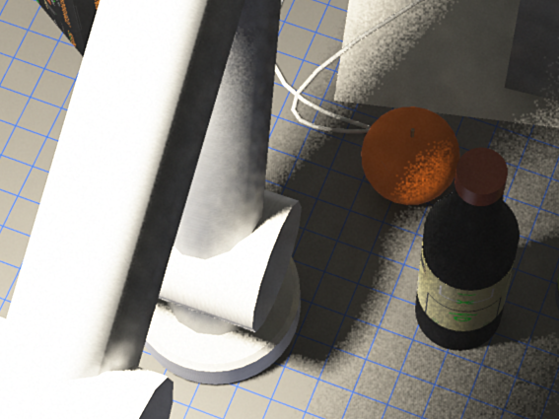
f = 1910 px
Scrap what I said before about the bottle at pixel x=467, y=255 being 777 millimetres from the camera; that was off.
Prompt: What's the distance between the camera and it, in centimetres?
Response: approximately 117 cm

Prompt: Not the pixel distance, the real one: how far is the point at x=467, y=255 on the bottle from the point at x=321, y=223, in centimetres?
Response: approximately 20.1 cm

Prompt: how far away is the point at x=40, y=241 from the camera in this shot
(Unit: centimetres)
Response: approximately 89.7 cm

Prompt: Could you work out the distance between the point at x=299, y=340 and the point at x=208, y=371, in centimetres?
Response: approximately 7.5 cm

